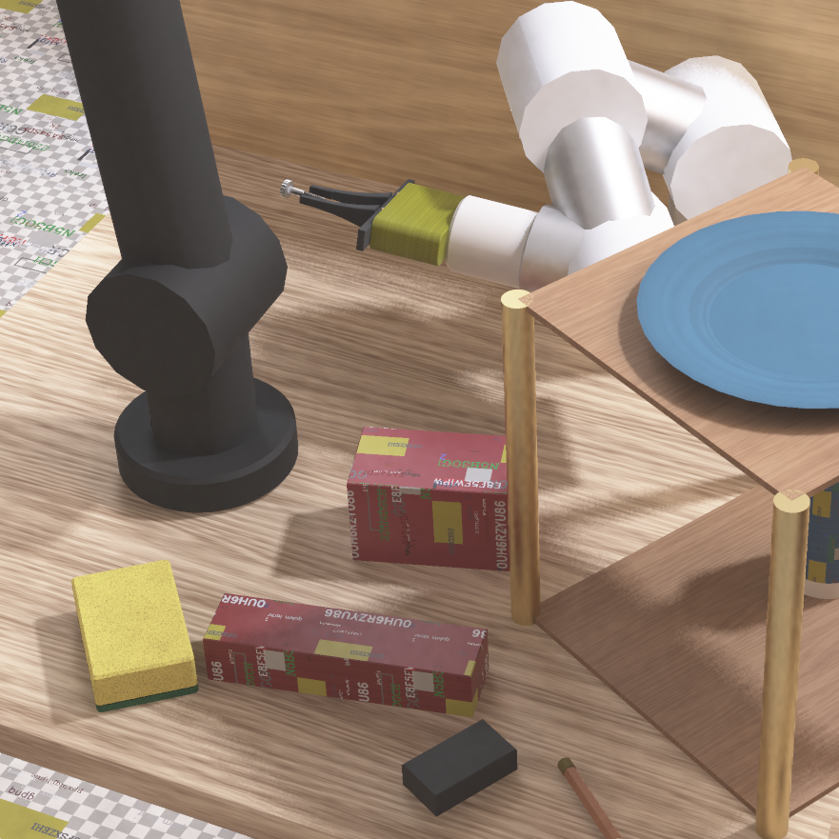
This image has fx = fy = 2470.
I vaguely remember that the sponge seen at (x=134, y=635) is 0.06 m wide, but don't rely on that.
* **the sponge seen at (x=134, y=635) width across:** 0.07 m.
